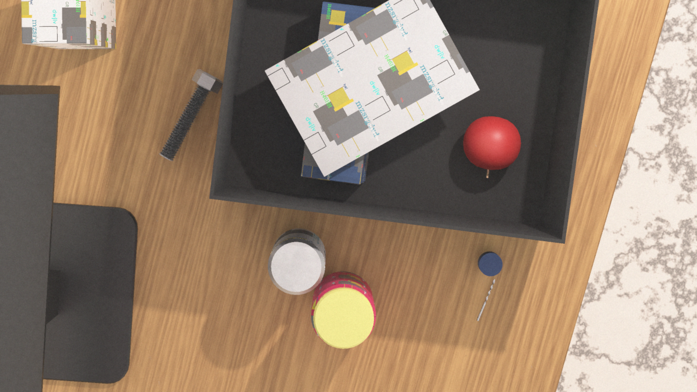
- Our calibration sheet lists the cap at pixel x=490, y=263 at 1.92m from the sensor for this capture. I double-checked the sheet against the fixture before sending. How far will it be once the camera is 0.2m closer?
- 1.72m.
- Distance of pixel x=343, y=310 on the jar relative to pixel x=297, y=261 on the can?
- 0.09m.
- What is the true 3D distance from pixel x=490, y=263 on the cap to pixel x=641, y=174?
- 1m.
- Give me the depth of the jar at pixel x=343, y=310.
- 1.79m.
